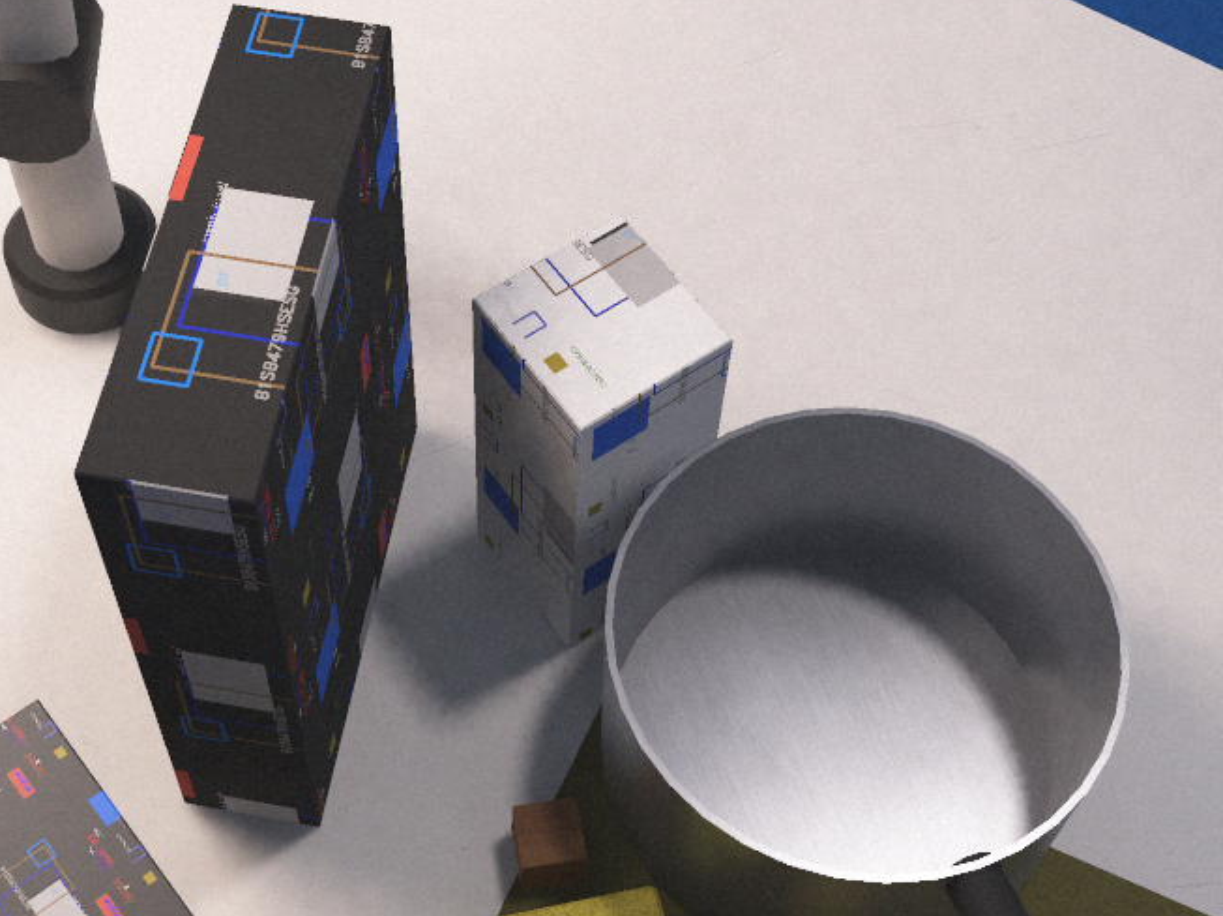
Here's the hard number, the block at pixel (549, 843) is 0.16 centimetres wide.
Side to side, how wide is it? 0.16 centimetres can't be right. It looks like about 2.7 centimetres.
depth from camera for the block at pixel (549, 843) About 87 centimetres.
